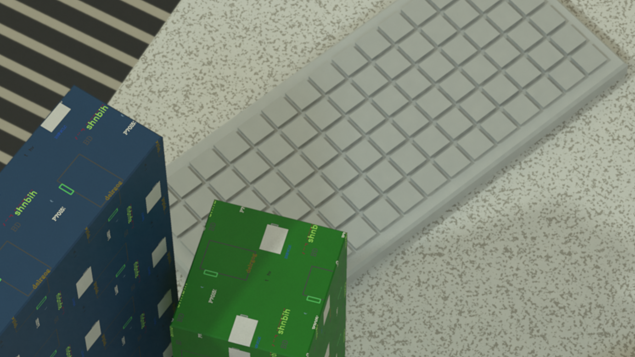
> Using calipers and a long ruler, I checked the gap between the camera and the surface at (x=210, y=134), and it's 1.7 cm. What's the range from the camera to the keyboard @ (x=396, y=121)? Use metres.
approximately 1.68 m
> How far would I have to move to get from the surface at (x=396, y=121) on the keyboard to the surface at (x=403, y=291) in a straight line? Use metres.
approximately 0.11 m
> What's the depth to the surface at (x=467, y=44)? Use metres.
approximately 1.7 m
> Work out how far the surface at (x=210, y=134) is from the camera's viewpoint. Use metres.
It looks closer to 1.68 m, so I'd double-check that 1.7 cm.
